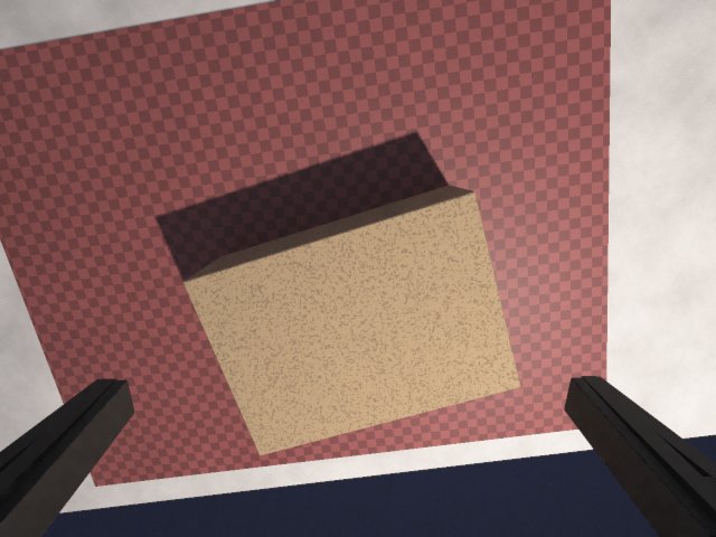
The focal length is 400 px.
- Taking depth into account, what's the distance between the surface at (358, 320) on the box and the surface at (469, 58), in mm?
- The distance is about 223 millimetres.
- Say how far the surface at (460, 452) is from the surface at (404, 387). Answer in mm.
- Close to 165 millimetres.
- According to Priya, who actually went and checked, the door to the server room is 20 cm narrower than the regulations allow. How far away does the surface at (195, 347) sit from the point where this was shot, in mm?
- It's roughly 378 millimetres from the lens.
